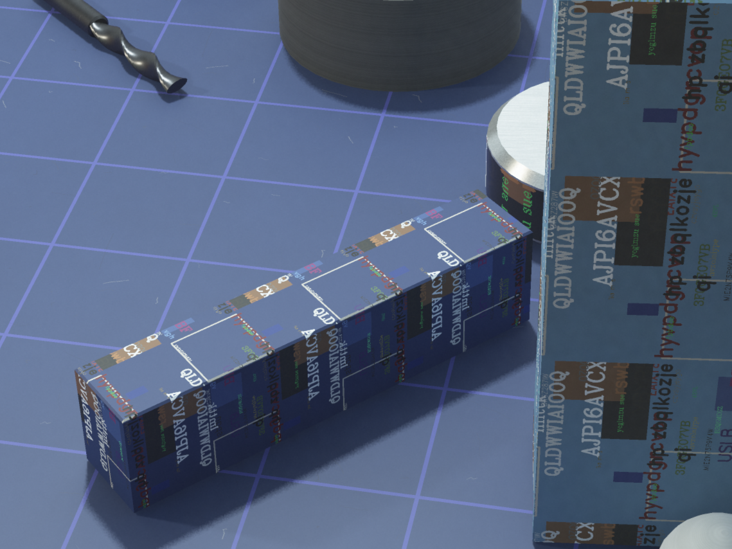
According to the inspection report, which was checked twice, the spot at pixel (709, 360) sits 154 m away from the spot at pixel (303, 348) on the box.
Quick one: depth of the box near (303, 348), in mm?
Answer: It's about 730 mm away.
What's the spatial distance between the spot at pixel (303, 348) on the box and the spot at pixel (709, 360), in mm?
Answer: It looks closer to 154 mm, so I'd double-check that 154 m.
